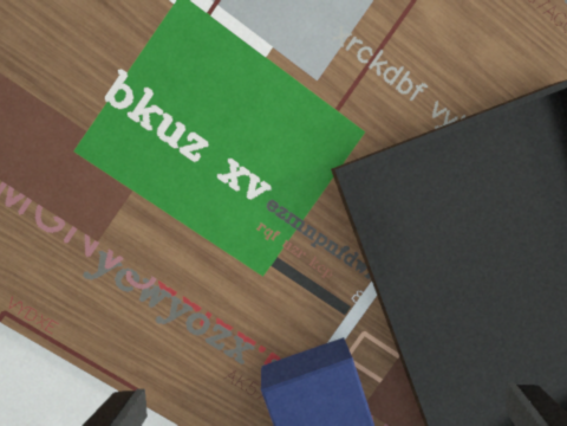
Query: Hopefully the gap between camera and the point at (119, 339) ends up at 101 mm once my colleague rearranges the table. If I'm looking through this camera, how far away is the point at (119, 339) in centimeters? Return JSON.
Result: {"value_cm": 16.6}
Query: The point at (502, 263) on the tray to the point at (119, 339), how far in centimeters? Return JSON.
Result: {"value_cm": 14}
